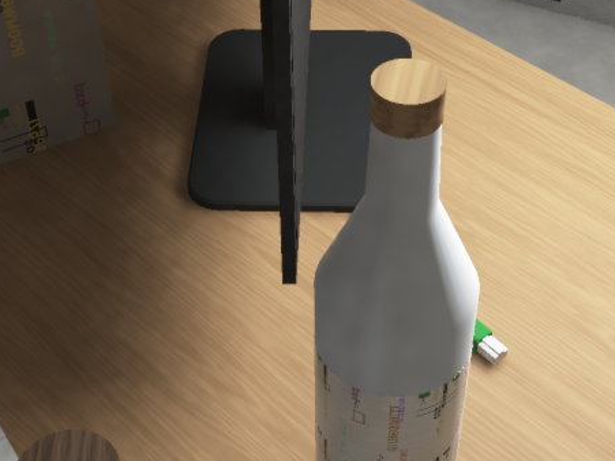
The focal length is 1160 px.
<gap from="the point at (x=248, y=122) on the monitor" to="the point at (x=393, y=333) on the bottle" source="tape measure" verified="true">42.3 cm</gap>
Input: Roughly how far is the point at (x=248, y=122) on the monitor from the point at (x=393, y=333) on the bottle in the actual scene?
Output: 42.3 cm
